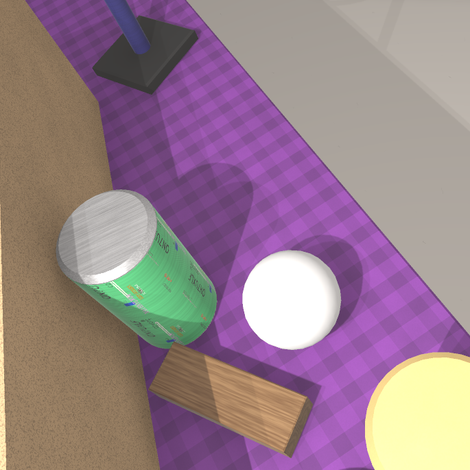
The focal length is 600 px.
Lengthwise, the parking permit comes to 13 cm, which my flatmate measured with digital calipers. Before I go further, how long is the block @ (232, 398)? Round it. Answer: 11 cm
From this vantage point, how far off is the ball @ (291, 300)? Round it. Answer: 37 cm
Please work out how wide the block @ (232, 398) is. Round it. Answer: 4 cm
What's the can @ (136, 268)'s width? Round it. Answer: 6 cm
